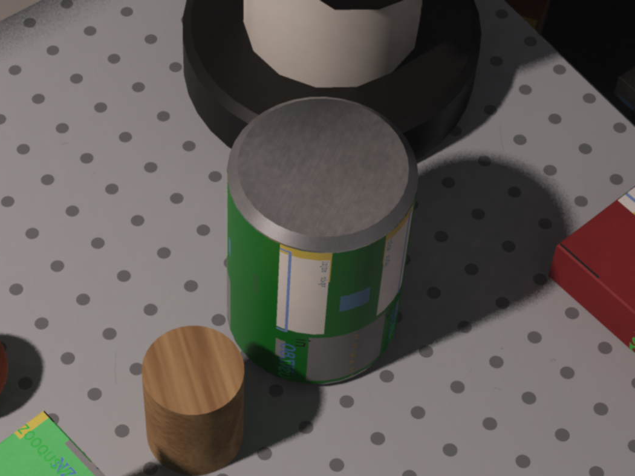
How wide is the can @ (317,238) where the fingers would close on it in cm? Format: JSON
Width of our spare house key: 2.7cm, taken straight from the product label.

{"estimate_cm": 7.2}

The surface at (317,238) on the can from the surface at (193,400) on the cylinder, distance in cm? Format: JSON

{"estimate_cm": 8.3}

